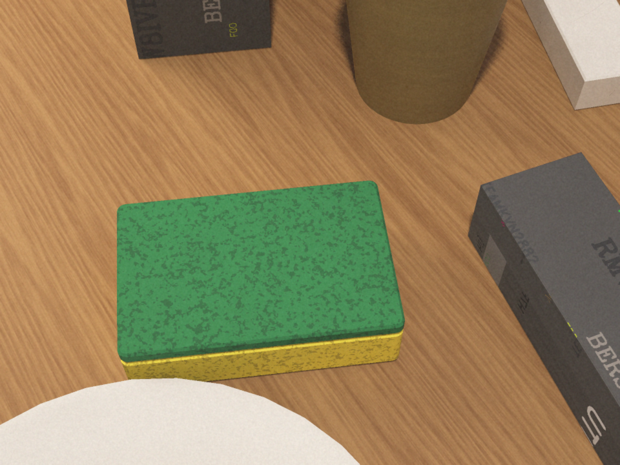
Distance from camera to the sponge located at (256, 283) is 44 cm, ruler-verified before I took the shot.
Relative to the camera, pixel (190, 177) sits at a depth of 53 cm.
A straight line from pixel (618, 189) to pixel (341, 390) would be 20 cm long.
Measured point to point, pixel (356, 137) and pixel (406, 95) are 4 cm apart.
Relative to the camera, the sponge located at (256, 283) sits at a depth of 44 cm.
